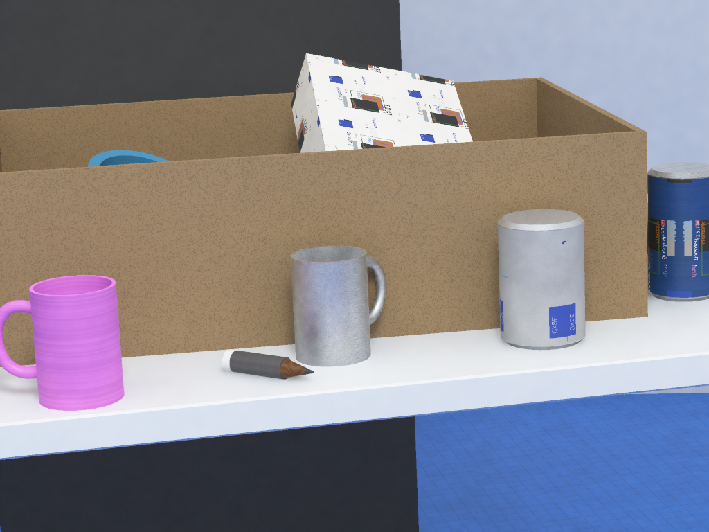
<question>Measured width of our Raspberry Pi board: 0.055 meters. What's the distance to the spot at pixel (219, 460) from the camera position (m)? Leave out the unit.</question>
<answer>3.25</answer>
